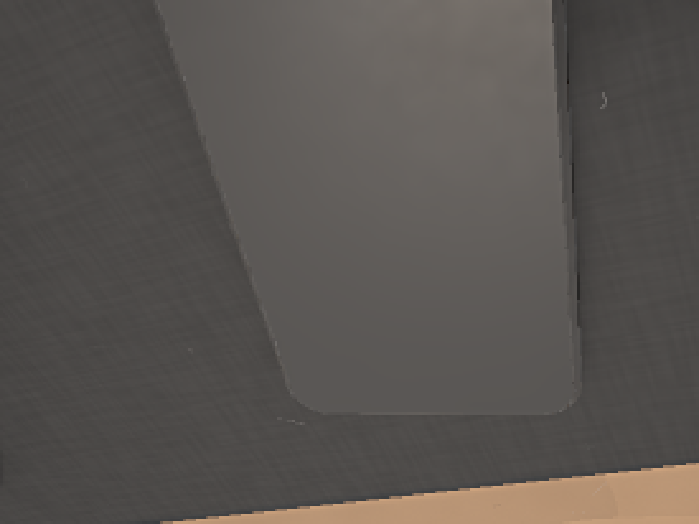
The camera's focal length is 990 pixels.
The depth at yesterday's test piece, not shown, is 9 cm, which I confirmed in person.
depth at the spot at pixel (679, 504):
27 cm.
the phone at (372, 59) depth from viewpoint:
19 cm.
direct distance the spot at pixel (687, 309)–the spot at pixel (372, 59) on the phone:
9 cm.
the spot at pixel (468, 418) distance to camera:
26 cm.
